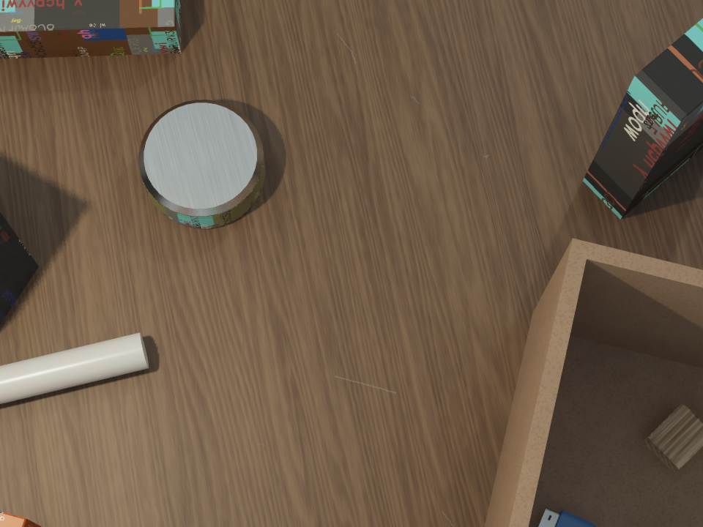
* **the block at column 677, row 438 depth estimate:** 93 cm
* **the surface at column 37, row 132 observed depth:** 101 cm
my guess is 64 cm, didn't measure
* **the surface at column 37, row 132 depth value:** 101 cm
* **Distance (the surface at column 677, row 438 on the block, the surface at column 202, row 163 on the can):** 36 cm
